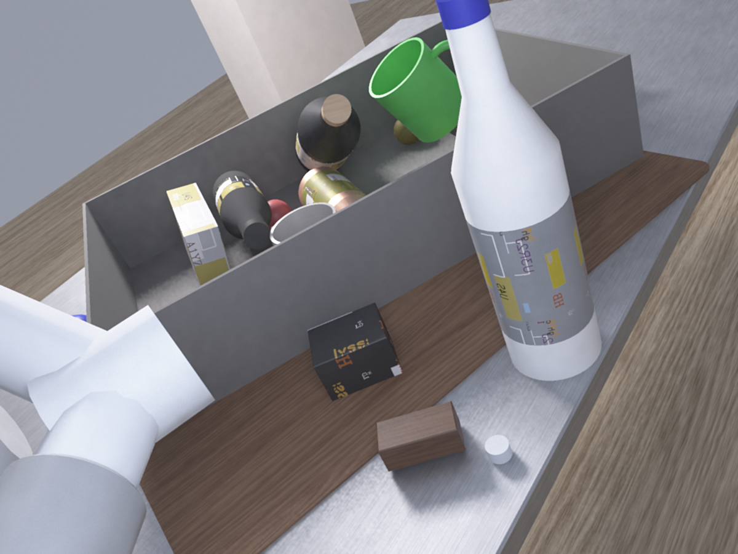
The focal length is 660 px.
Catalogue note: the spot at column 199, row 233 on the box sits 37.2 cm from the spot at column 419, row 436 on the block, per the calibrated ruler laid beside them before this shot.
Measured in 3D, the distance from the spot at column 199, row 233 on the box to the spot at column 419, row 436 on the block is 37.2 cm.
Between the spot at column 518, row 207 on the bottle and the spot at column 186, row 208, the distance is 48.6 cm.
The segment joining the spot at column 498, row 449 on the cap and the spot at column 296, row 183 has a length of 60.8 cm.
